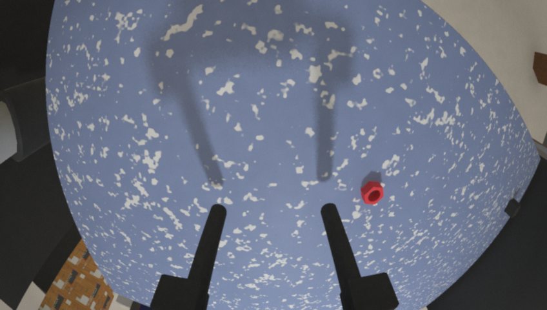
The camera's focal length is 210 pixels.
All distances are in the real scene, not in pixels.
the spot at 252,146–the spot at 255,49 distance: 0.059 m.
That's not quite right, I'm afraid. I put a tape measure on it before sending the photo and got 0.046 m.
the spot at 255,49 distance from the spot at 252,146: 0.046 m.
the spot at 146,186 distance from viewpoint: 0.109 m.
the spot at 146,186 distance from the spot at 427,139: 0.177 m.
